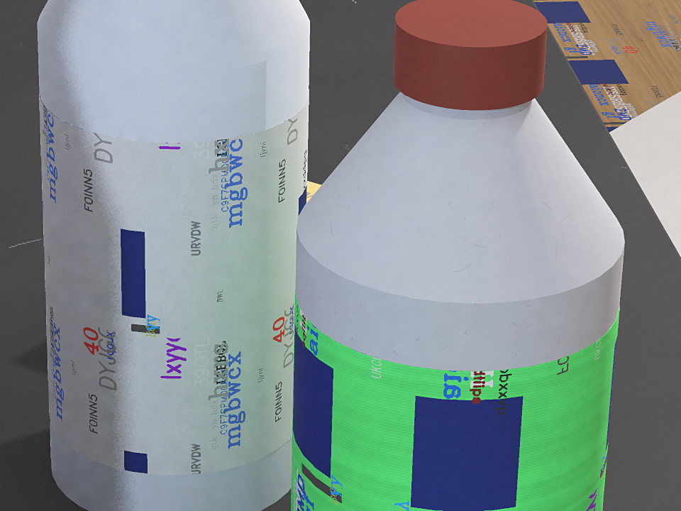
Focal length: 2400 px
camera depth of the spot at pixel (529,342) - 467 mm
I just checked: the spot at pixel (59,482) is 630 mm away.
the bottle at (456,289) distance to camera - 491 mm
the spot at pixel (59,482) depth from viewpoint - 630 mm
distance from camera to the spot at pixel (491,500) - 511 mm
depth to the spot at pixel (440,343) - 494 mm
